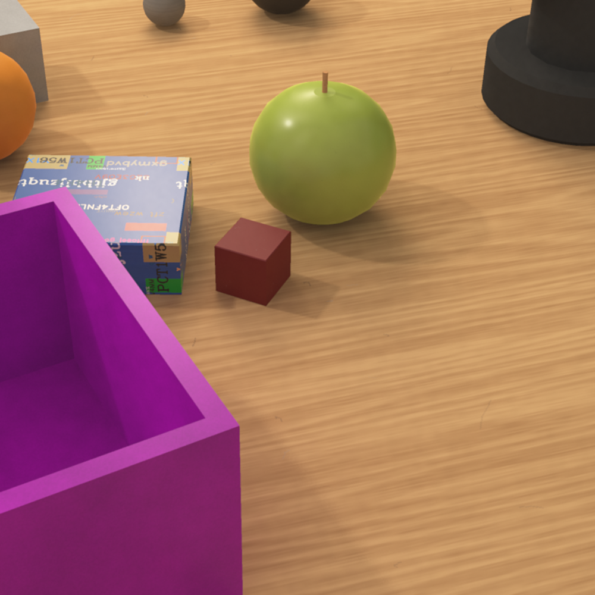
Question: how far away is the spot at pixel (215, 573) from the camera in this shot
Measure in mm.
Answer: ~381 mm.

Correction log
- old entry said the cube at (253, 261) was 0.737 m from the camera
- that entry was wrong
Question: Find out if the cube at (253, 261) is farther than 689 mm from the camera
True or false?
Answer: False.

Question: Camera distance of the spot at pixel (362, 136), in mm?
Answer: ~533 mm.

